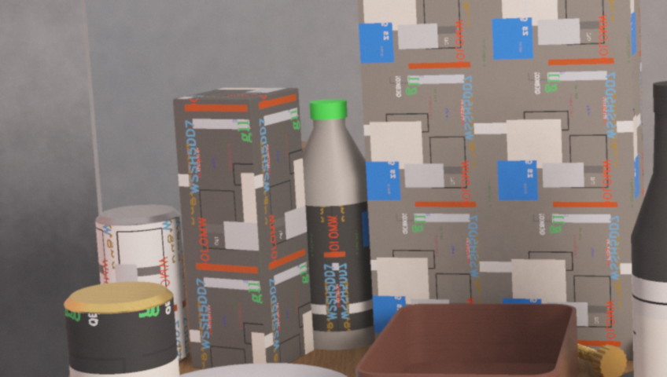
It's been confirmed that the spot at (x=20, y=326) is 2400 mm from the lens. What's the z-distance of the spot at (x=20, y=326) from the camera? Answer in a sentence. That's 2400 mm.
